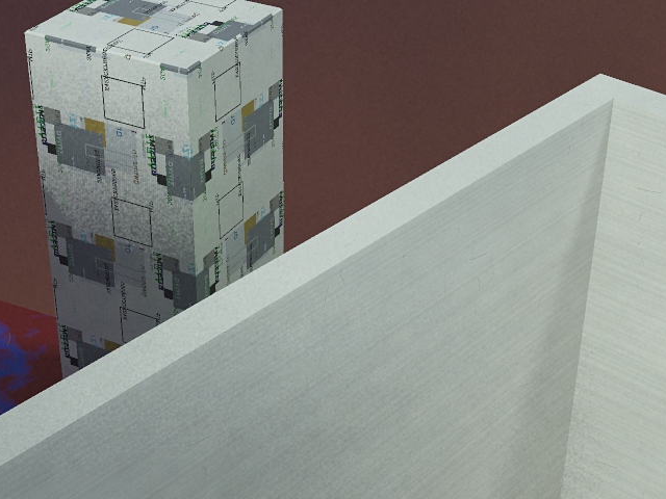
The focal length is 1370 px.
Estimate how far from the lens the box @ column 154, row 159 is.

513 mm

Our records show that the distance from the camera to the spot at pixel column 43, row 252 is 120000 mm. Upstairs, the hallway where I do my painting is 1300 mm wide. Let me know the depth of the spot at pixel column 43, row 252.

120000 mm can't be right. It looks like about 2169 mm.

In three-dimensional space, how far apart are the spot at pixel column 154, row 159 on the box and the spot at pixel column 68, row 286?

86 mm

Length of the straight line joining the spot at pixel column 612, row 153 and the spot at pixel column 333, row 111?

2209 mm

